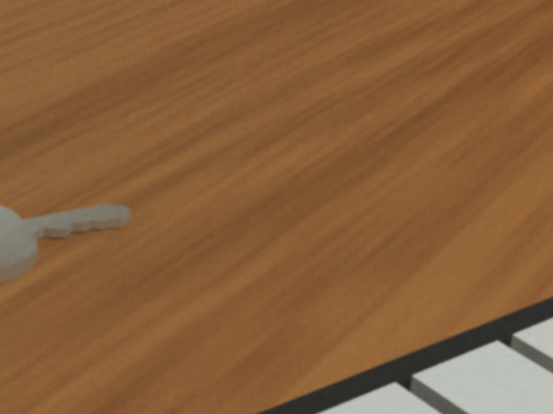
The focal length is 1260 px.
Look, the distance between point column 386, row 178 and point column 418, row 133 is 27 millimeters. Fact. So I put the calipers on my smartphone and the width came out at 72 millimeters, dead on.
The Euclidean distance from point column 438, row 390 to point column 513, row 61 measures 186 millimeters.
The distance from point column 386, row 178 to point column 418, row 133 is 27 millimeters.
